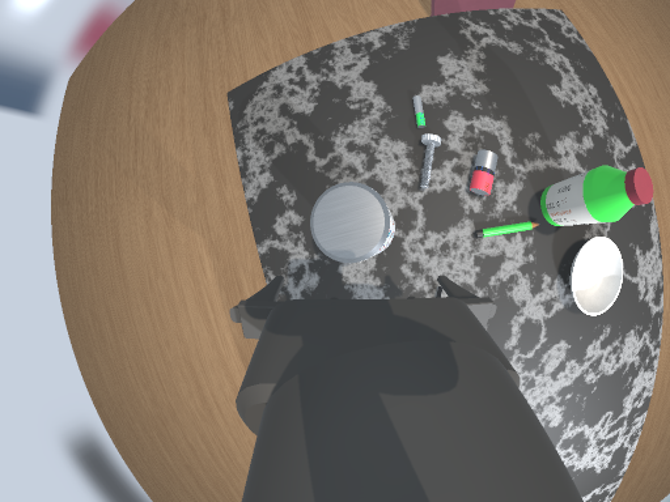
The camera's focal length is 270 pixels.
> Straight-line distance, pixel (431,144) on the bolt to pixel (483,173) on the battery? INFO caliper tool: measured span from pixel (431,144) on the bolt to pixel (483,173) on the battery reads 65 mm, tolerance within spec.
65 mm
